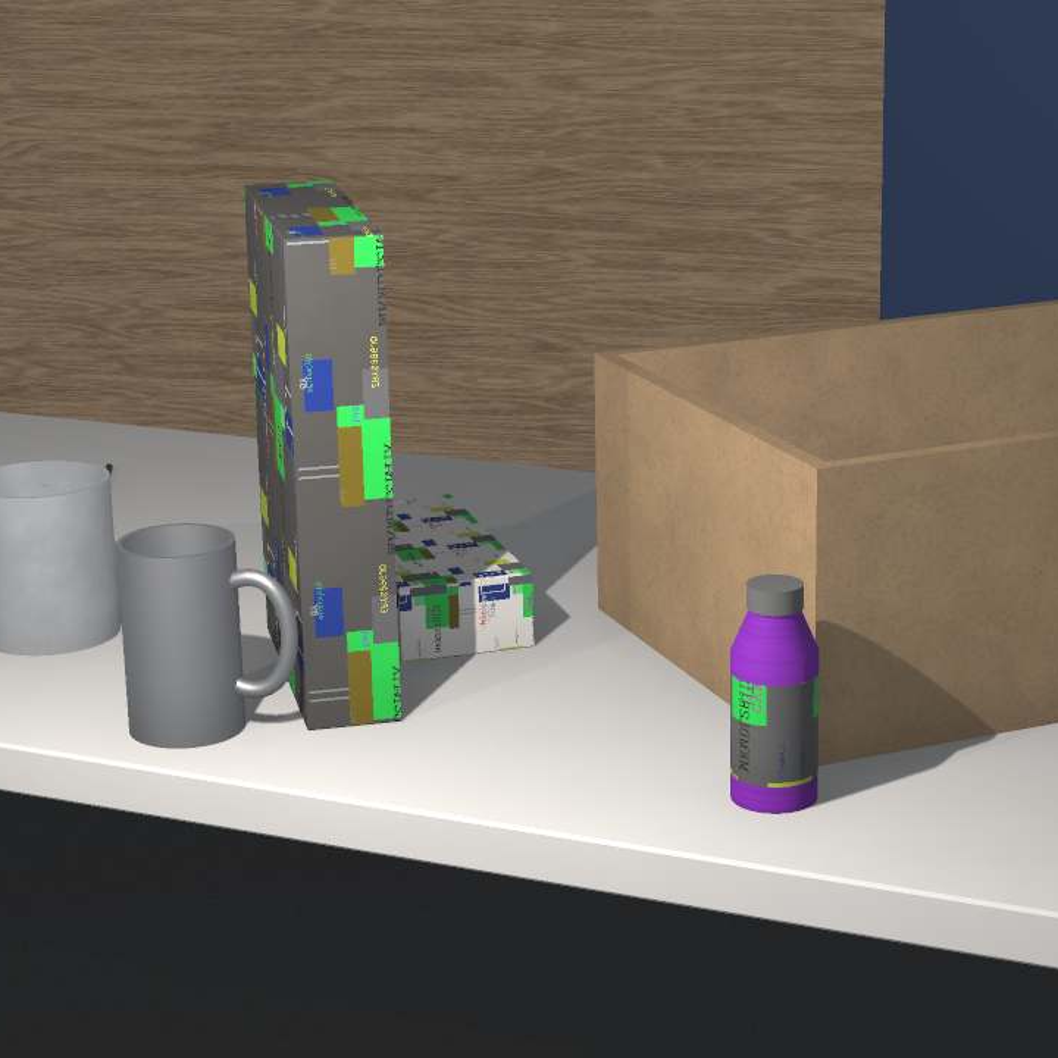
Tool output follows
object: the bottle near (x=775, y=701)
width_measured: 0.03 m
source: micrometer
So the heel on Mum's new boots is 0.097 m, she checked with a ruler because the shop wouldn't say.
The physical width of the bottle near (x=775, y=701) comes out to 0.03 m.
